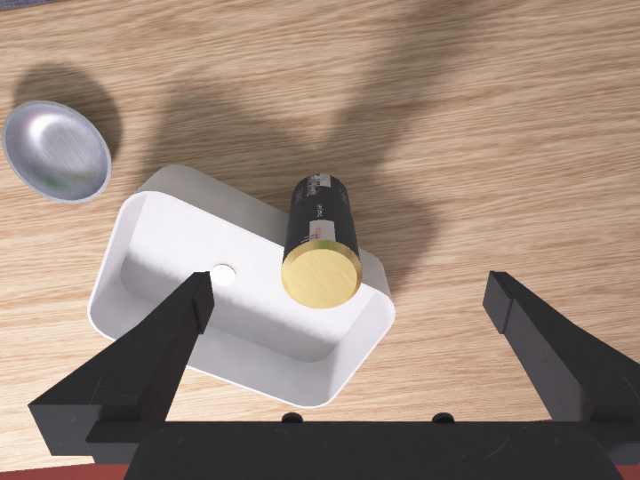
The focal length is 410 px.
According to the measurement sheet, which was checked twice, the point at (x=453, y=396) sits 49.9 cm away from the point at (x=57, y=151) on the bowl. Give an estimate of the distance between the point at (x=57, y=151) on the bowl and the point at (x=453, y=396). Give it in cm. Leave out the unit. 49.9
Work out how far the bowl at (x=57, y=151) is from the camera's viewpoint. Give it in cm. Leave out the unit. 35
